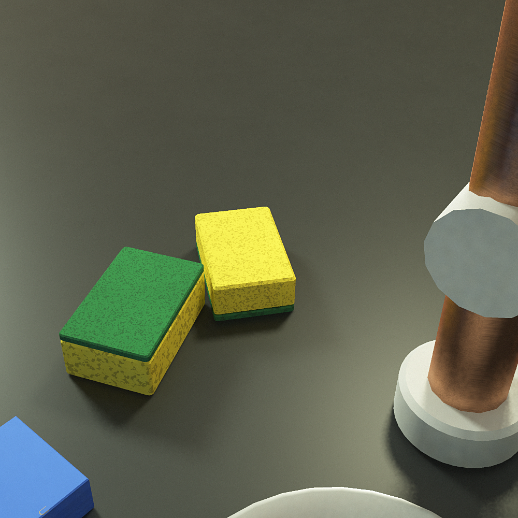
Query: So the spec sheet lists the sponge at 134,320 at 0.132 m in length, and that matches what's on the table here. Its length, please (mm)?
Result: 132 millimeters.
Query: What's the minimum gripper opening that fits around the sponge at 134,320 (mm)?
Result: 92 millimeters.
